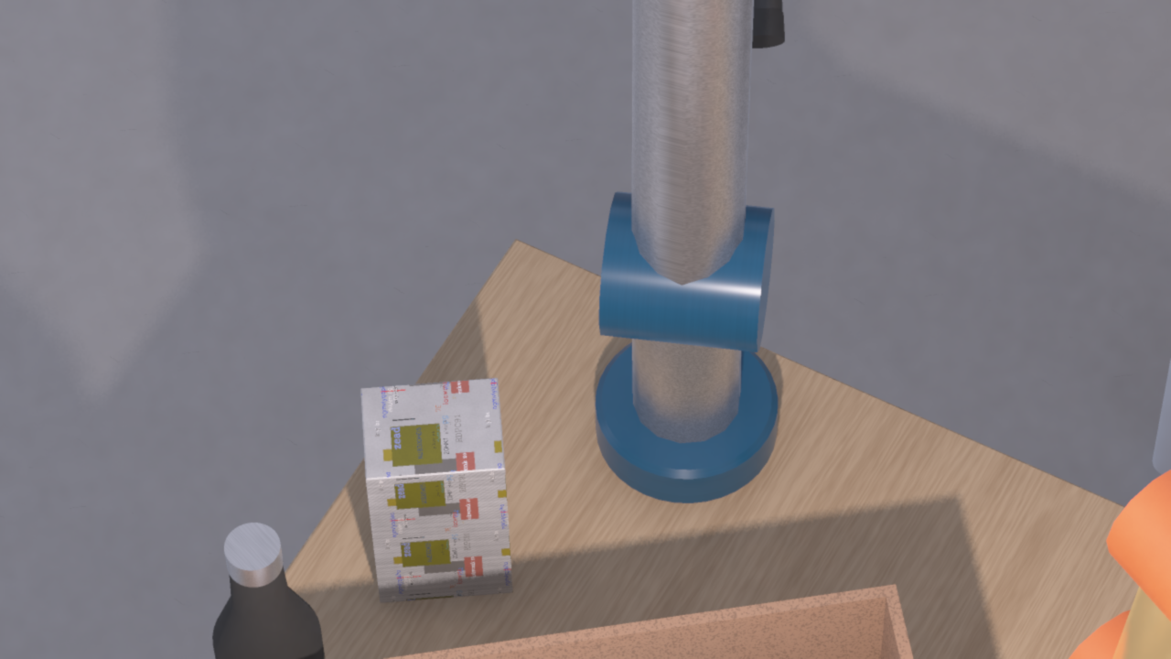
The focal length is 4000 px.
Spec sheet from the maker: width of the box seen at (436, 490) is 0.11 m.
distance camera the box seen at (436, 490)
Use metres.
~3.19 m
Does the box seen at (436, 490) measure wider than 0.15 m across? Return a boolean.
false
